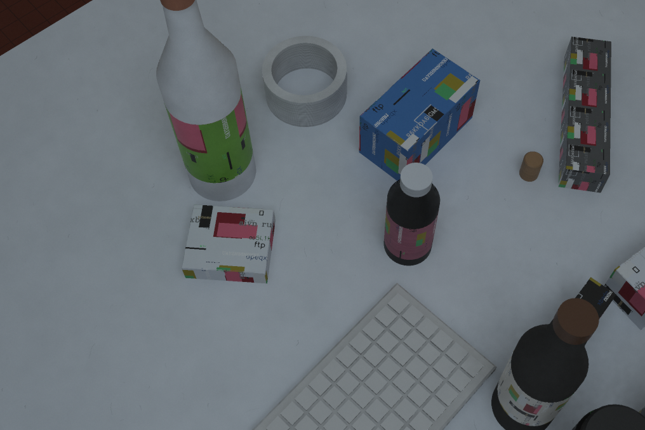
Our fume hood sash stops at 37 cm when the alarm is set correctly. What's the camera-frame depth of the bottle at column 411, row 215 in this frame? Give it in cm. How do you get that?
Physical span ≈ 4.9 cm
Edges: (386, 211), (437, 216)
Apparent span = √((437 - 386)² + (216 - 211)²) = 51 px
Focal length ≈ 840 px
Distance from the camera = focal length × physical span / apparent span = 840 × 4.9 / 51 = 80.7 cm
